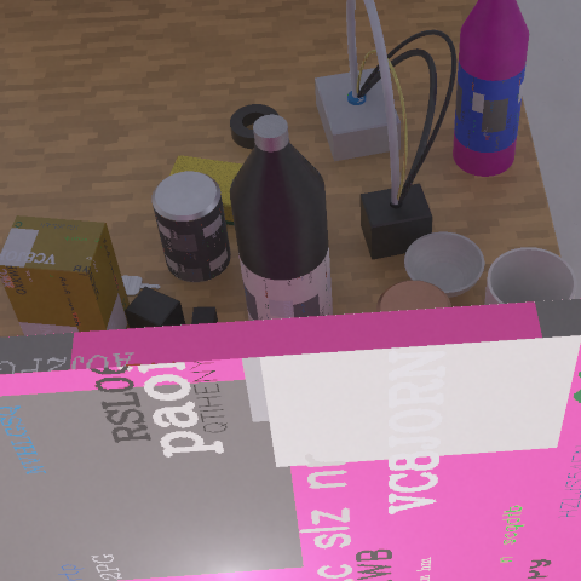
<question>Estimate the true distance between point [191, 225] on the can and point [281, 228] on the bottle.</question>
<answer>About 211 mm</answer>
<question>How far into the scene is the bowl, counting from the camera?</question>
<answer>About 1270 mm</answer>
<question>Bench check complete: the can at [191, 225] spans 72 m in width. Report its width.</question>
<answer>About 72 mm, going by the photo. Is 72 m a typo?</answer>
